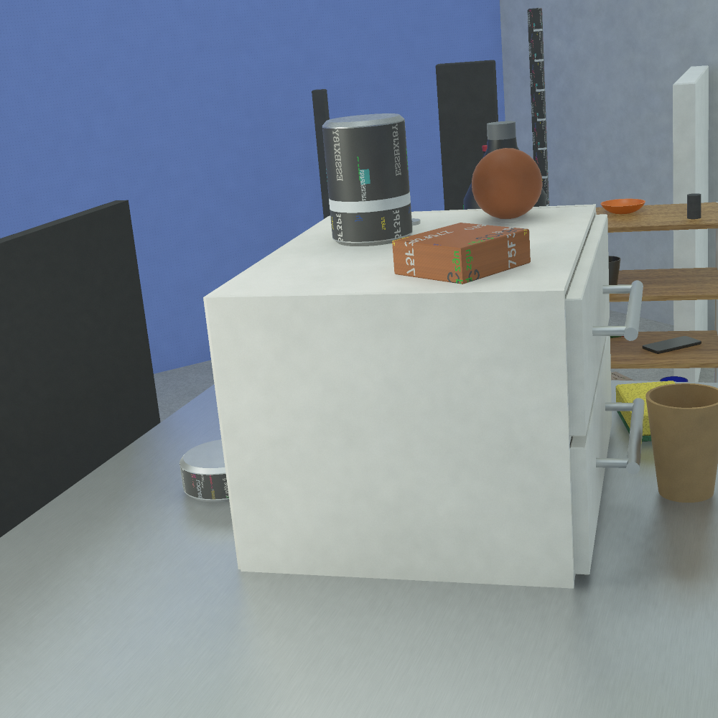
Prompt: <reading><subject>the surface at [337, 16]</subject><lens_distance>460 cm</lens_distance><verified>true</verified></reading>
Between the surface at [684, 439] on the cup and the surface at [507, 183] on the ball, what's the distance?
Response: 28.1 cm

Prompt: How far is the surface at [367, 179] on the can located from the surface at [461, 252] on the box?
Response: 18.8 cm

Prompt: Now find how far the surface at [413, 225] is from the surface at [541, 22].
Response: 317.5 cm

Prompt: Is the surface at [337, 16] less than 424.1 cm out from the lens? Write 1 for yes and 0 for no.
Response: 0

